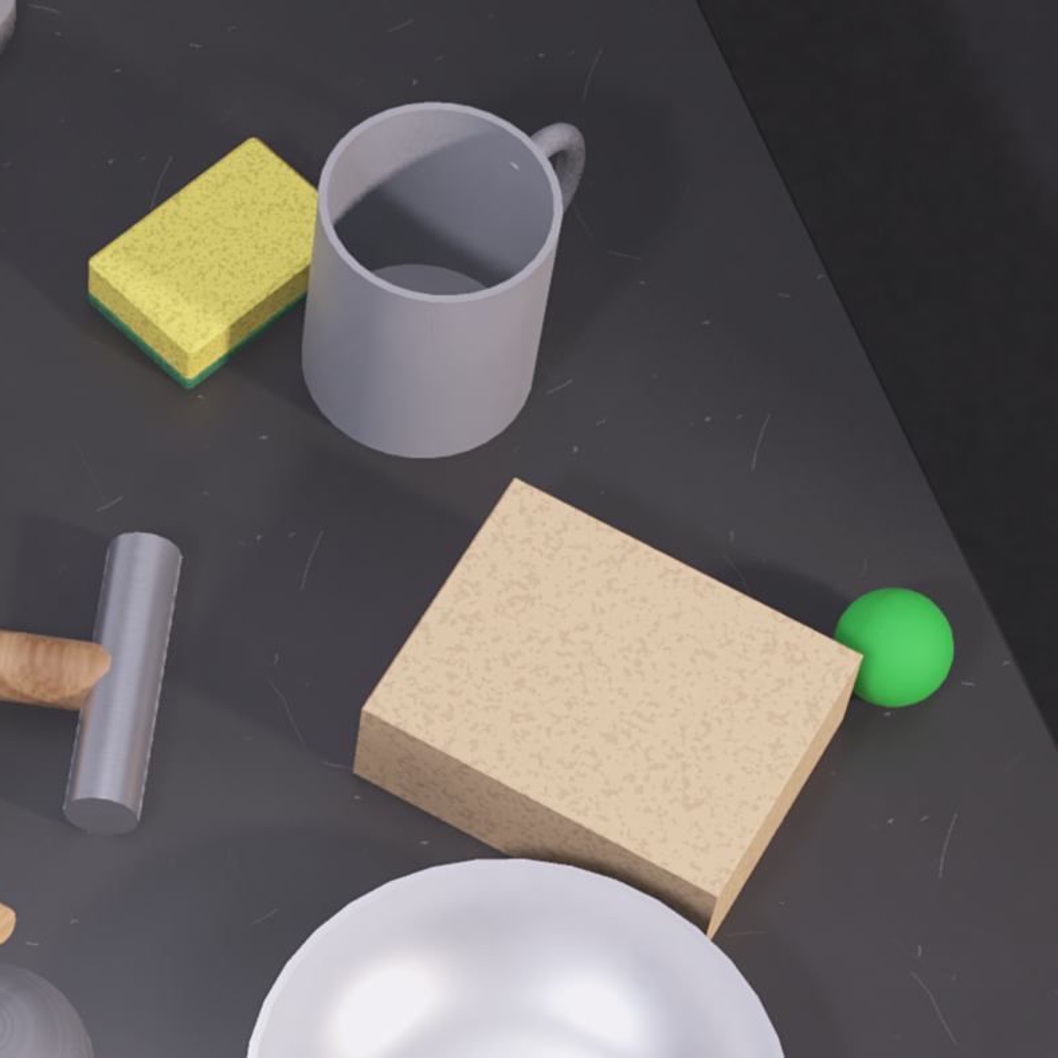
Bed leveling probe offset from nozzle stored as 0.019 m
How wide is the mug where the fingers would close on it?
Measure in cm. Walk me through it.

Depth ≈ 169.0 cm
Opposite edges: (311, 259), (545, 300)
Size in pixels = √((545 - 311)² + (300 - 259)²) = 238 px
Focal length ≈ 4690 px
True size = depth × size in pixels / focal length = 169.0 × 238 / 4690 = 8.6 cm
